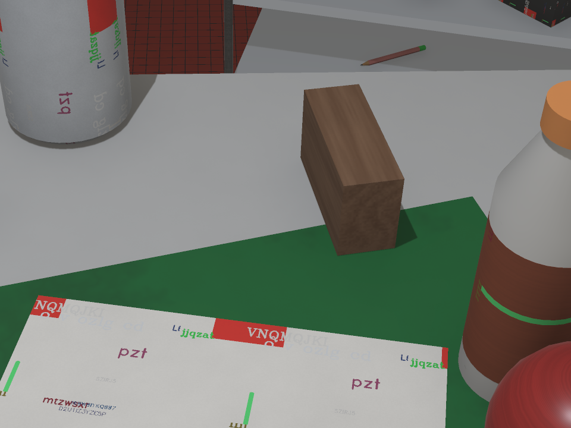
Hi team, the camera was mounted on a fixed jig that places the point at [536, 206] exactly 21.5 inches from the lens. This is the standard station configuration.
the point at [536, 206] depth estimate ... 21.5 inches
